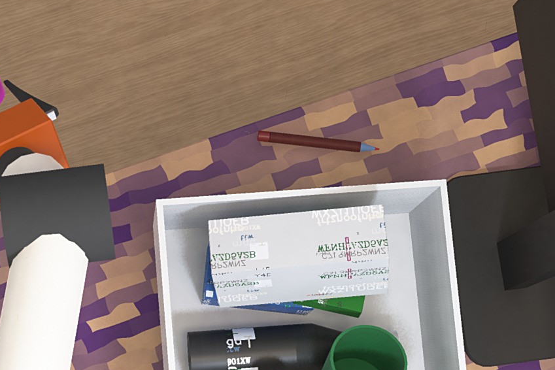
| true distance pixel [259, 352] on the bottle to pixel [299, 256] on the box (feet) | 0.5 |
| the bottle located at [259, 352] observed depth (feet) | 5.1 |
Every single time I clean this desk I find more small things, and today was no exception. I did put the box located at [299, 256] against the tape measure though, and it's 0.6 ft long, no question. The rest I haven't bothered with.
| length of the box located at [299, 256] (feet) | 0.6 |
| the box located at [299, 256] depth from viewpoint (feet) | 4.9 |
